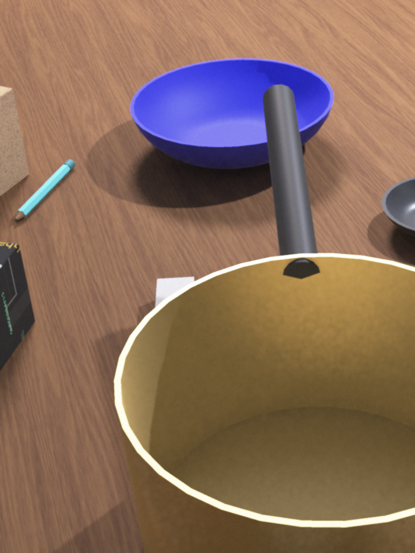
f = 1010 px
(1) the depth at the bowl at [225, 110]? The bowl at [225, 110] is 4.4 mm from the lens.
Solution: I think there's been a mix-up: it looks like 975 mm, not 4.4 mm.
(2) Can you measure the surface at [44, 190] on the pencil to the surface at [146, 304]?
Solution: 192 mm.
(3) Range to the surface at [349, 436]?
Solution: 608 mm.
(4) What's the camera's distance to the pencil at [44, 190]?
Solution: 875 mm.
